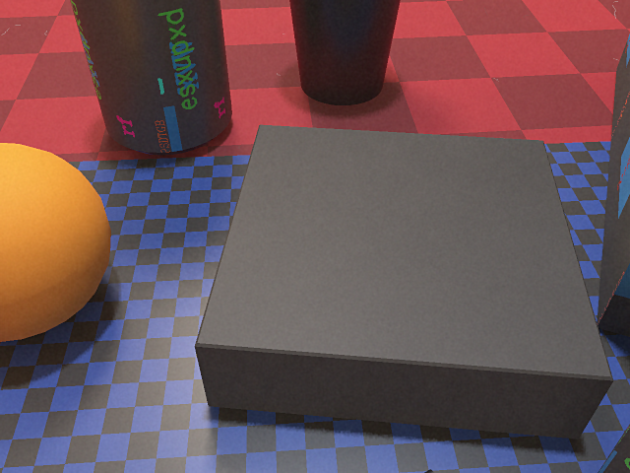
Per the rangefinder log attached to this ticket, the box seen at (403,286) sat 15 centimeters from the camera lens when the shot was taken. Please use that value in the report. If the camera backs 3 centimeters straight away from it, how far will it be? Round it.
18 centimeters

